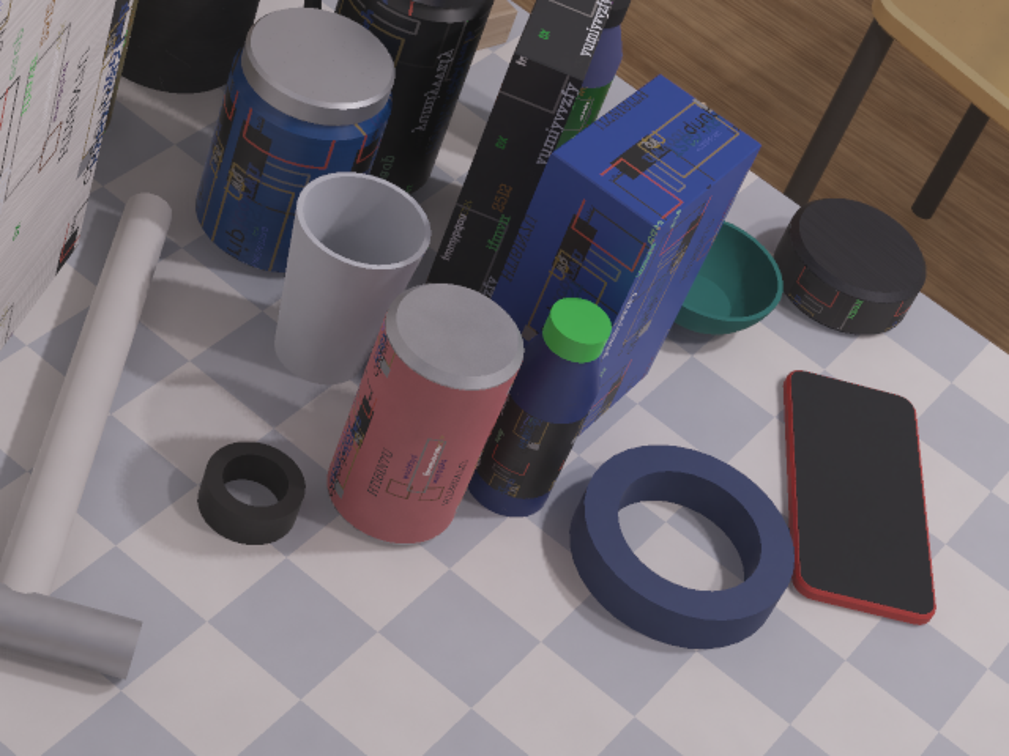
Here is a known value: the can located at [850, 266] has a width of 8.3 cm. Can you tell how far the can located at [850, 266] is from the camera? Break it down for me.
Actual size: about 8.3 cm (your figure)
Edges: (787, 229), (911, 303)
Size in pixels = sqrt((911 - 787)^2 + (303 - 229)^2) = 144 px
Focal length: about 2270 px
Depth = focal length * actual size / size in pixels = 2270 * 8.3 / 144 = 130.8 cm
